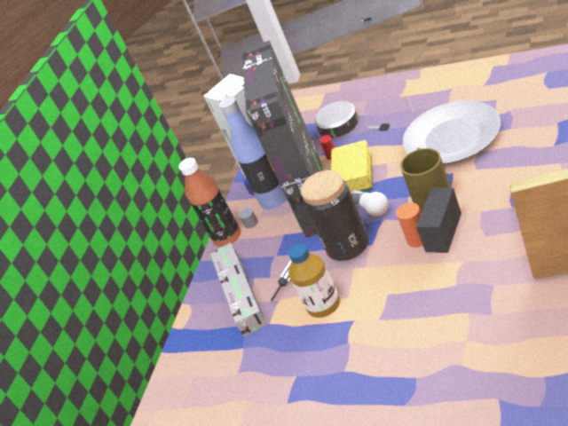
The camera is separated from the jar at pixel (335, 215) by 138 centimeters.
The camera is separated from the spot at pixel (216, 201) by 154 centimeters.
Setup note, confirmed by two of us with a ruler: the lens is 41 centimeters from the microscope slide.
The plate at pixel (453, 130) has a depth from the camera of 160 centimeters.
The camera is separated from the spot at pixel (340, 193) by 137 centimeters.
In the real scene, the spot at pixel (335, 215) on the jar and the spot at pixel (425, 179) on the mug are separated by 16 centimeters, point to point.
